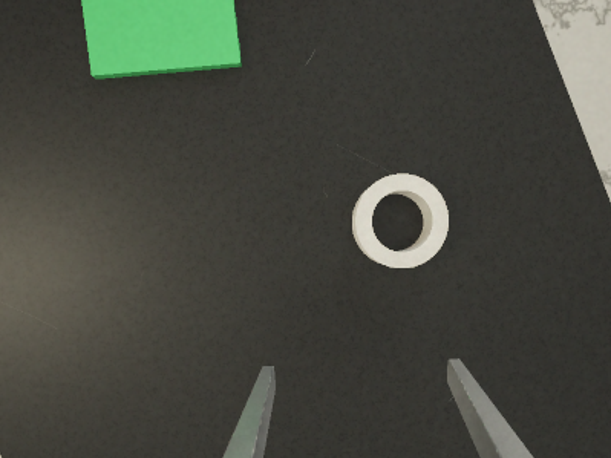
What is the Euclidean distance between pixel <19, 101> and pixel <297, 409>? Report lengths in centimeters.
22.2
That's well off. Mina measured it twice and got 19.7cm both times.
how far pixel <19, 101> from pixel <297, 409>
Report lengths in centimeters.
19.7
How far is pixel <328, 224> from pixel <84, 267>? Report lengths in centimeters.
11.8
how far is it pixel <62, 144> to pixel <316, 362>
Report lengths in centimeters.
15.9
